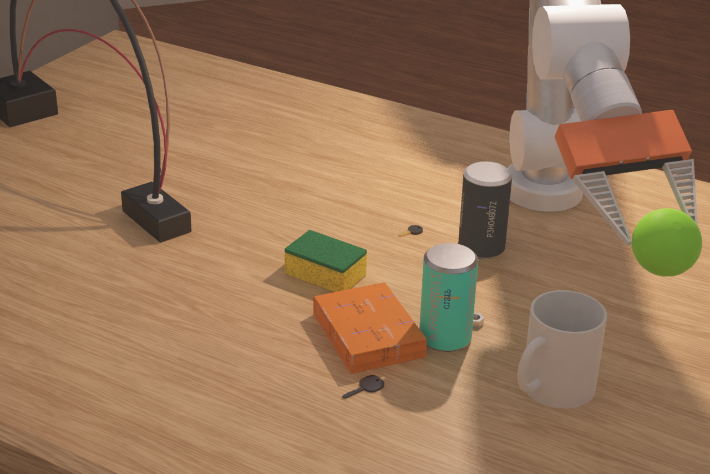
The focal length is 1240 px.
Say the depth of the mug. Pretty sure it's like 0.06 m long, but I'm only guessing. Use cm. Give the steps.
True size ≈ 13.8 cm
Opposite edges: (552, 407), (570, 291)
Size in pixels = √((570 - 552)² + (407 - 291)²) = 117 px
Depth = focal length · true size / size in pixels = 1240 · 13.8 / 117 = 146.3 cm
